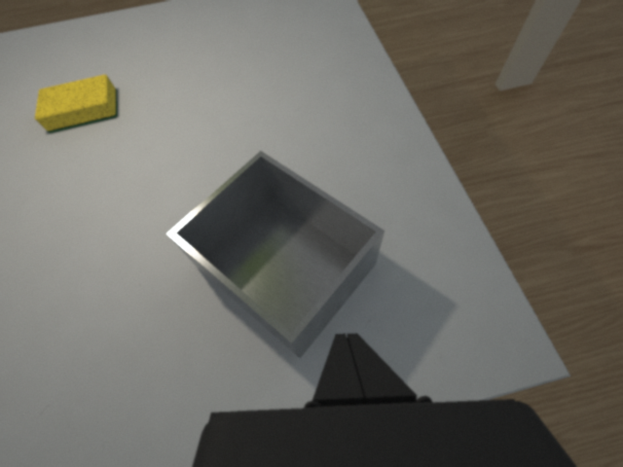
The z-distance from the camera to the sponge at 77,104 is 21.5 inches.
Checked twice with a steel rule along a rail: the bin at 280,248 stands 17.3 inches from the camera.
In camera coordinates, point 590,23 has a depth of 64.8 inches.
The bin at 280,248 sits 17.3 inches from the camera.
